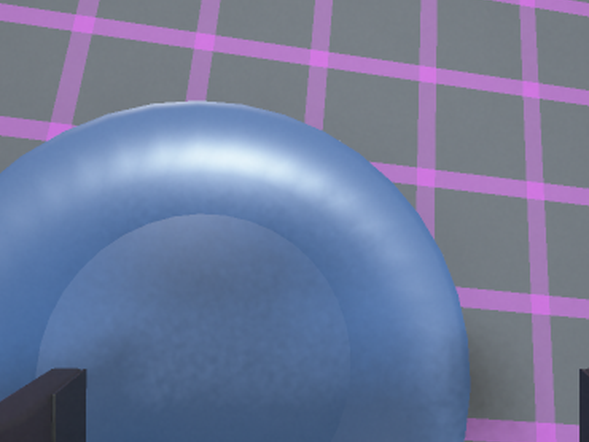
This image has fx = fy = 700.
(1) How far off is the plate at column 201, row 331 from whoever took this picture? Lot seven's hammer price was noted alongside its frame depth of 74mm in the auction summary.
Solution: 254mm
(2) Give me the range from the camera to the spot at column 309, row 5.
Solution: 301mm
